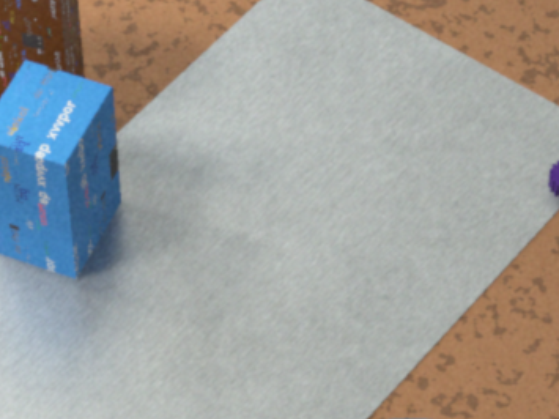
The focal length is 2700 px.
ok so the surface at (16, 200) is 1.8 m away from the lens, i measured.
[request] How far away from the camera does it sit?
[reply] 1.8 m
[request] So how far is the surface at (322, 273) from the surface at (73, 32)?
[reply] 0.24 m
